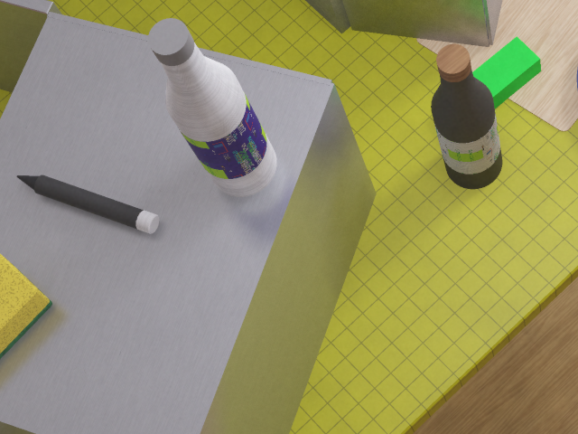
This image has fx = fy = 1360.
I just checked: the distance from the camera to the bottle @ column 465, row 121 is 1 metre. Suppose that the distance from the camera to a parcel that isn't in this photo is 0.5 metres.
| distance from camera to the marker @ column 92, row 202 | 0.932 metres |
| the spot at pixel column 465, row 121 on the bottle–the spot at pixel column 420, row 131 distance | 0.138 metres |
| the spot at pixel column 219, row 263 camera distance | 0.91 metres |
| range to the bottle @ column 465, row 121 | 1 metre |
